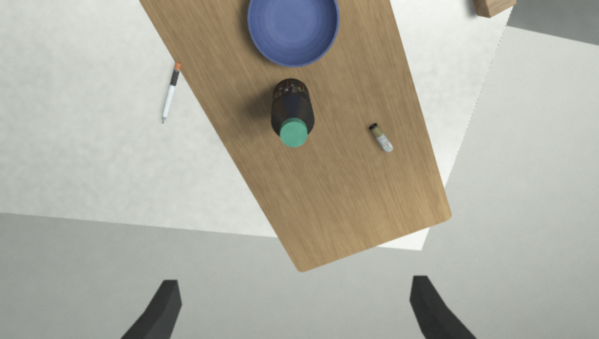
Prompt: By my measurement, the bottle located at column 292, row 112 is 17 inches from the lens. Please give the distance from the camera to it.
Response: 17 inches.

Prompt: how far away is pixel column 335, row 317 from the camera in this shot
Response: Roughly 76.3 inches.

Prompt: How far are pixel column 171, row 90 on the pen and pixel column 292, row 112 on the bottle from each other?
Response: Roughly 8.2 inches.

